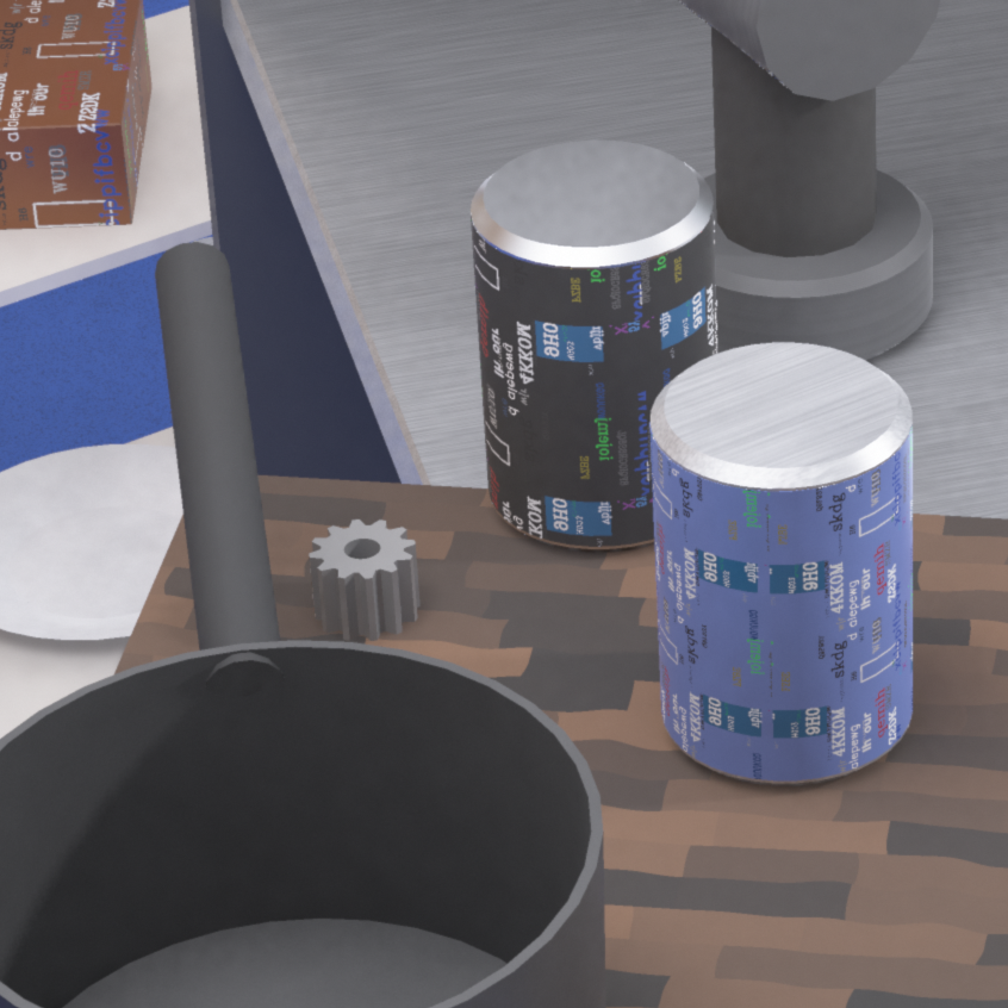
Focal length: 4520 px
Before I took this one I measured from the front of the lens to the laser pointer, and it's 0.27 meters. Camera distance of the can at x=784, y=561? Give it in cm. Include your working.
Physical size ≈ 12.7 cm
Opposite edges: (781, 343), (781, 785)
Apparent size = 785 − 343 = 442 px
Depth = focal length × physical size / apparent size = 4520 × 12.7 / 442 = 129.9 cm
